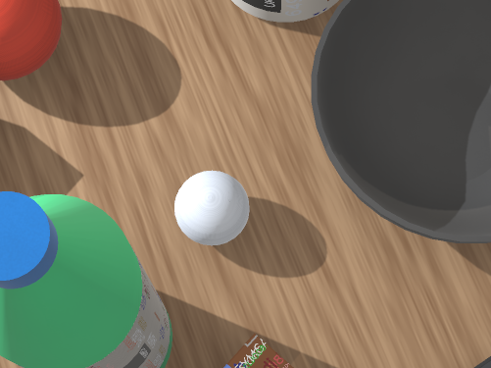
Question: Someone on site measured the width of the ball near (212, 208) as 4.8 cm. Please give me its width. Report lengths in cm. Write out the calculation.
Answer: Real span = 4.8 cm (from the question)
No estimate is needed, so the answer is 4.8 cm.
